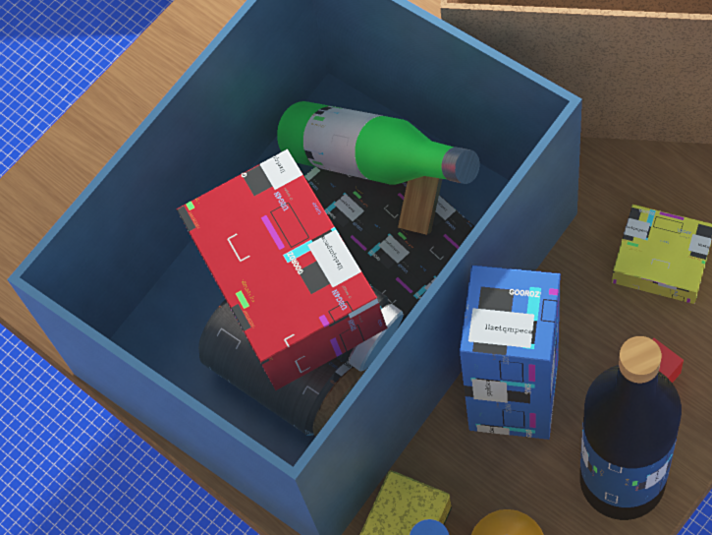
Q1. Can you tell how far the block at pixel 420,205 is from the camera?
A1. 1.56 meters

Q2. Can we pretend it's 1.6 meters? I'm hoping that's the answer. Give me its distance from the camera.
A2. 1.56 meters

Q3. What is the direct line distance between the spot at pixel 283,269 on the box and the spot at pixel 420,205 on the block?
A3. 0.22 meters

